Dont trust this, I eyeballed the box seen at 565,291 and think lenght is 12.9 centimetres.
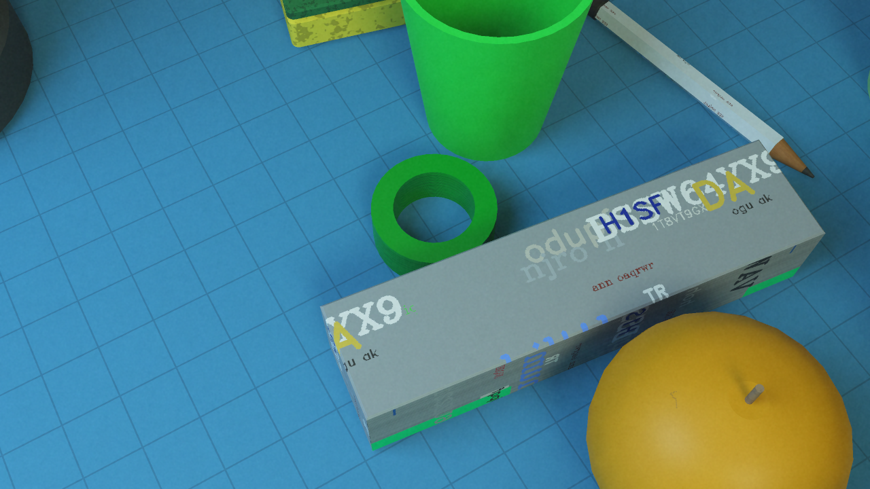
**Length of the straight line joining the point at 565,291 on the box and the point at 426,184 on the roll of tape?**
8.3 centimetres

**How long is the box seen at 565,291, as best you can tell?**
18 centimetres

